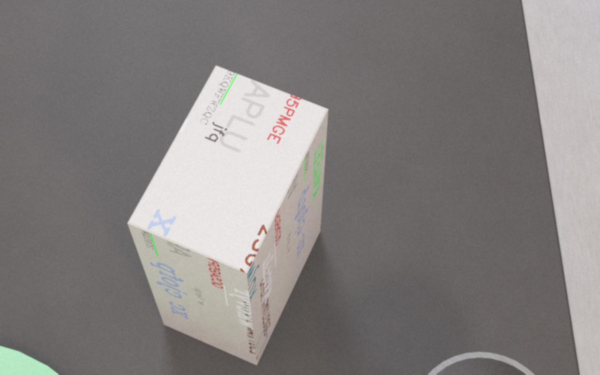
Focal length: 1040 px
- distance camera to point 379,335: 63cm
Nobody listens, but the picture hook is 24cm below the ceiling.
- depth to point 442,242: 66cm
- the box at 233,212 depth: 49cm
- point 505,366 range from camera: 54cm
